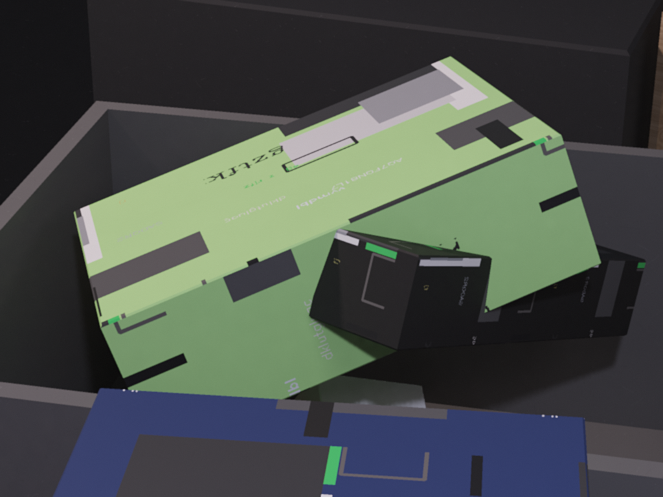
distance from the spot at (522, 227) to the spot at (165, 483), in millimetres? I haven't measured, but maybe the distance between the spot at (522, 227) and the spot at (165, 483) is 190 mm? 236 mm
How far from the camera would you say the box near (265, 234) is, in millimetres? 667 mm
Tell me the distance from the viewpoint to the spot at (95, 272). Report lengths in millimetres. 696 mm
